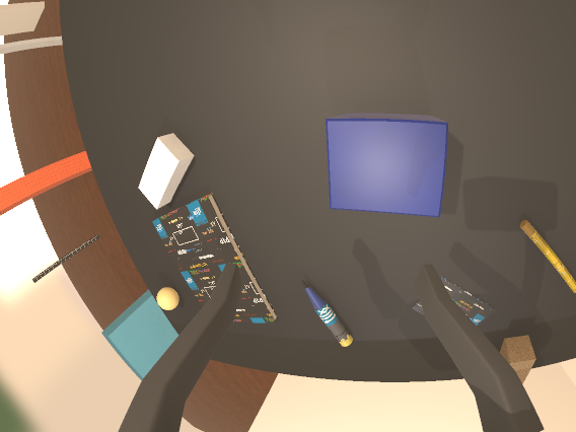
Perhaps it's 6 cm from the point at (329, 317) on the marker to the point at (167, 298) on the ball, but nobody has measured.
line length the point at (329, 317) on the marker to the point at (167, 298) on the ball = 27 cm
